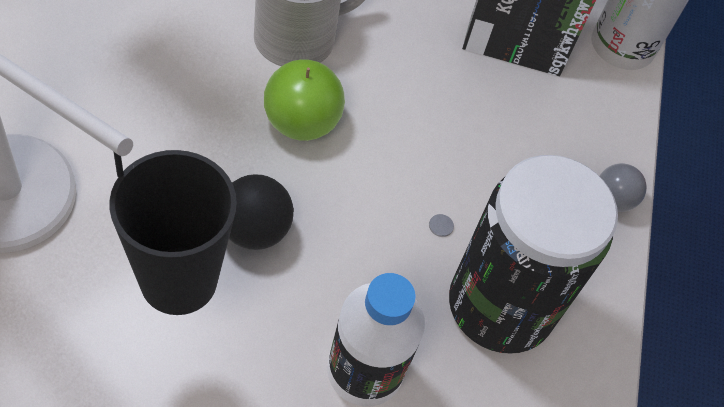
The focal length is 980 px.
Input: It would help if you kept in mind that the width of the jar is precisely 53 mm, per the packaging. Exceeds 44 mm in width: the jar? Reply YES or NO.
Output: YES
